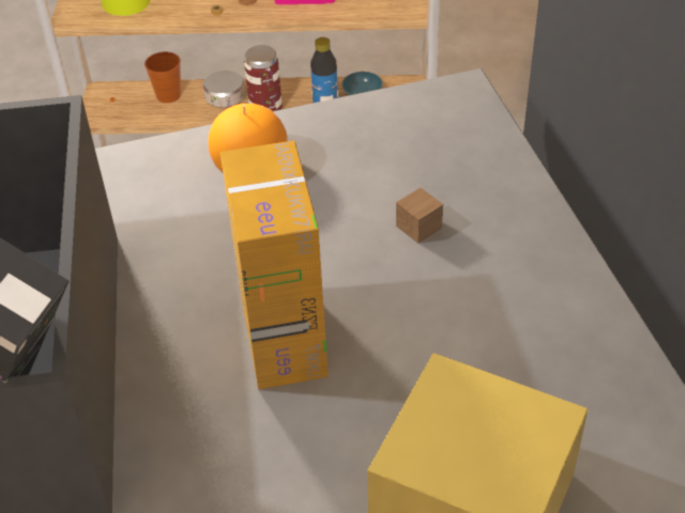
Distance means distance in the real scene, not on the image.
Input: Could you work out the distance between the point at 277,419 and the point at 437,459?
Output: 0.177 meters.
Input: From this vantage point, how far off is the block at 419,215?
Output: 1.003 meters.
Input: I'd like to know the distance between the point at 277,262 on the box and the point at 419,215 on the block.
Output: 0.233 meters.
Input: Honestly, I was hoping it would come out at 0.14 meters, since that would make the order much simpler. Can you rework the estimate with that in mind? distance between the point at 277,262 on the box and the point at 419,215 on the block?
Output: 0.233 meters.
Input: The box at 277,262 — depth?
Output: 0.806 meters.
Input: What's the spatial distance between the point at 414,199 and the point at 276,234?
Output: 0.26 meters.
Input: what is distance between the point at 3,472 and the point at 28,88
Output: 2.093 meters.
